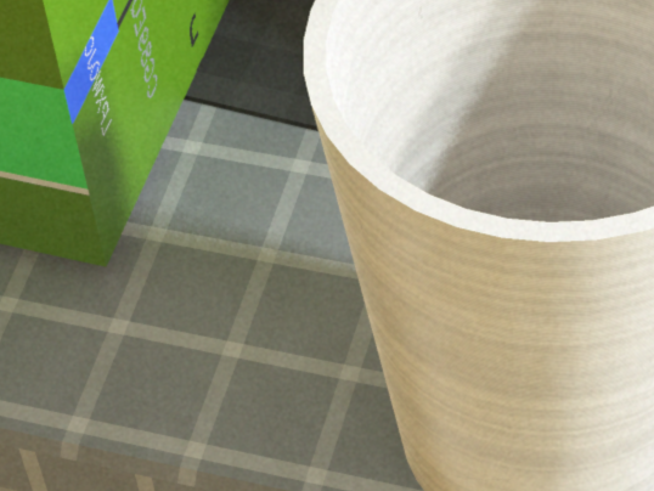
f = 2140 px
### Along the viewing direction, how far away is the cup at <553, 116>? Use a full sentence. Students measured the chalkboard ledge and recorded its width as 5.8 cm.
The cup at <553, 116> has a depth from the camera of 33 cm.

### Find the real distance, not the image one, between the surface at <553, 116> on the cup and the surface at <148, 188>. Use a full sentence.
The direct distance between the surface at <553, 116> on the cup and the surface at <148, 188> works out to 9 cm.

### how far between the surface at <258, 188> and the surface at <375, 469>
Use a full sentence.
A string stretched from the surface at <258, 188> to the surface at <375, 469> would measure 6.4 cm.

